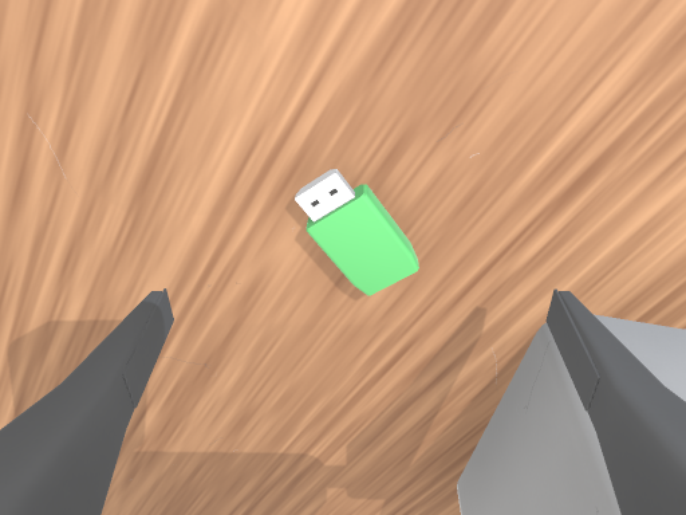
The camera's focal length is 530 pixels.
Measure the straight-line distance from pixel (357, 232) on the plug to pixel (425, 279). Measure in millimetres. 32
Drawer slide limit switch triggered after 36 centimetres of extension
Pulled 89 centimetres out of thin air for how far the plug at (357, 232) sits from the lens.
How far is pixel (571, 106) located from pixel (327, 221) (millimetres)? 69
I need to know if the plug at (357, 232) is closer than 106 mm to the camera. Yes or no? No
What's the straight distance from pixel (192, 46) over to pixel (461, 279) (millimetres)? 101
